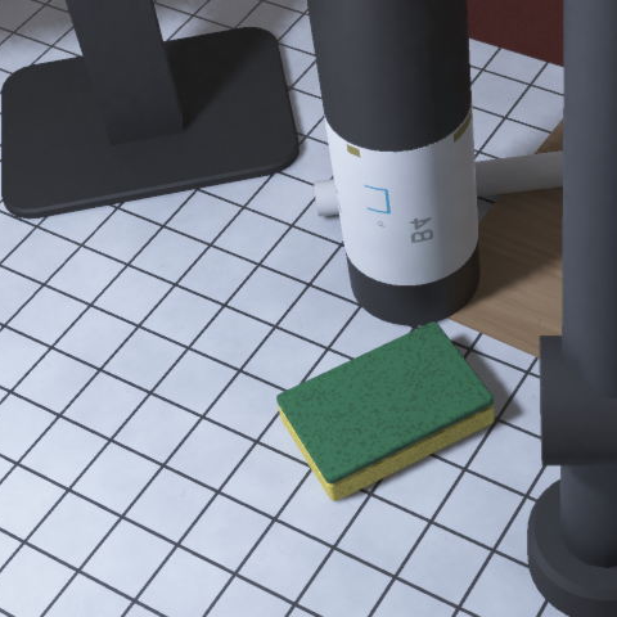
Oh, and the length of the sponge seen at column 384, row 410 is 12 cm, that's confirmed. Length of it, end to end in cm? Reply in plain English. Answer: The answer is 12 cm.
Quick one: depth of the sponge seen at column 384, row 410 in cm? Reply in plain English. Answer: Depth: 86.1 cm.
